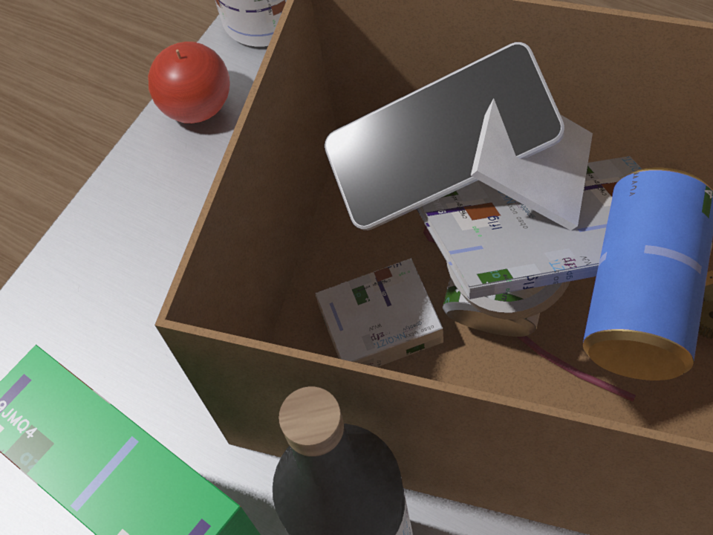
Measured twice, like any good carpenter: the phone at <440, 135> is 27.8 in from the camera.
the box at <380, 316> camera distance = 32.1 in.
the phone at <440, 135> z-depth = 27.8 in.
